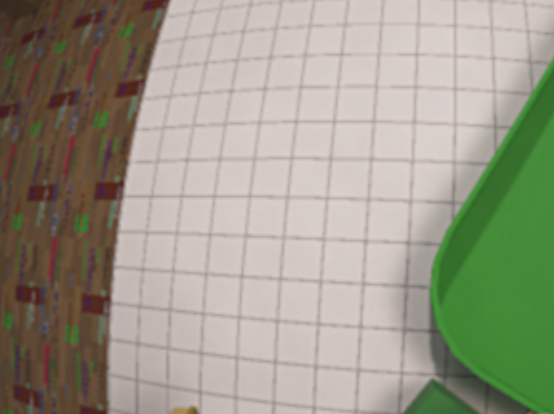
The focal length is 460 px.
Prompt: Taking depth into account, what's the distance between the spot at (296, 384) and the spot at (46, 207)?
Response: 59.2 in

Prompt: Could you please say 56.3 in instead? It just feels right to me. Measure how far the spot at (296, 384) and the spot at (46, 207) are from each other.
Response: 59.2 in

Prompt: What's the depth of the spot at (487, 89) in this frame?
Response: 8 in

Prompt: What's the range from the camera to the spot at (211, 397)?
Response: 8.3 in

